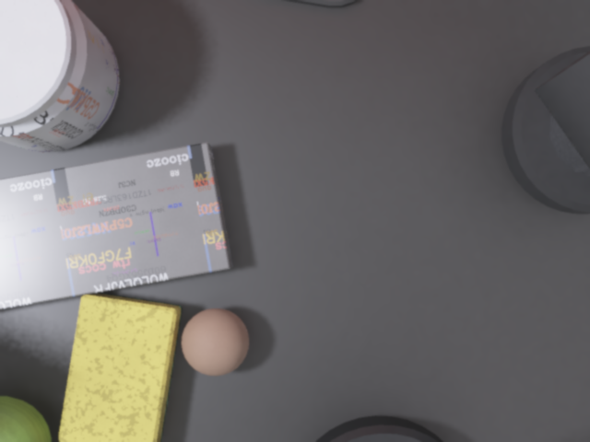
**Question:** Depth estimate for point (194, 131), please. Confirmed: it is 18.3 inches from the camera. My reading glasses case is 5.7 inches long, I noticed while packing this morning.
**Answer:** 18.3 inches

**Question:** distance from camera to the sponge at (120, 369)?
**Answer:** ~17.2 inches

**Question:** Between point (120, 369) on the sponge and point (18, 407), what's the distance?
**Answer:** ~2.1 inches

